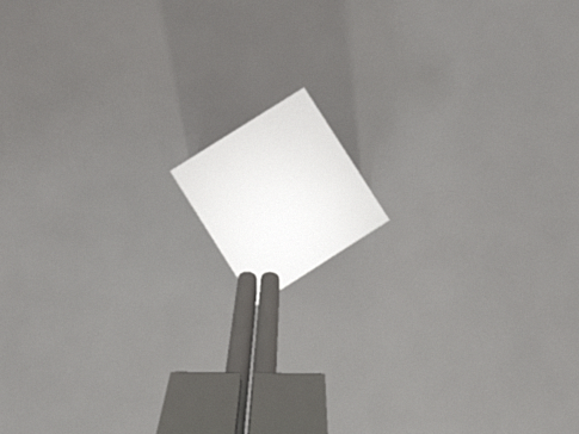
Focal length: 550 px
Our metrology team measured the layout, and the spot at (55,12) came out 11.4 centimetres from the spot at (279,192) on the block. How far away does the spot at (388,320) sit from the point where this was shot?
Seen from the camera, the spot at (388,320) lies at a depth of 19 centimetres.

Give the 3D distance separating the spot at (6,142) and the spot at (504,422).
The segment joining the spot at (6,142) and the spot at (504,422) has a length of 19.8 centimetres.

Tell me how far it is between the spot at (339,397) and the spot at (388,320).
The spot at (339,397) and the spot at (388,320) are 3.1 centimetres apart.

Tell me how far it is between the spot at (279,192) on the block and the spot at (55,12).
Straight-line distance, the spot at (279,192) on the block to the spot at (55,12): 11.4 centimetres.

